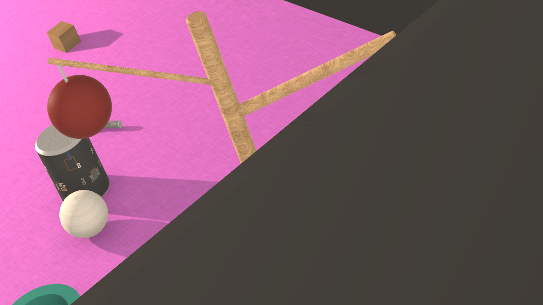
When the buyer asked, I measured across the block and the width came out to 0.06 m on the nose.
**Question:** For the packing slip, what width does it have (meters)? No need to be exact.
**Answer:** 0.06 m

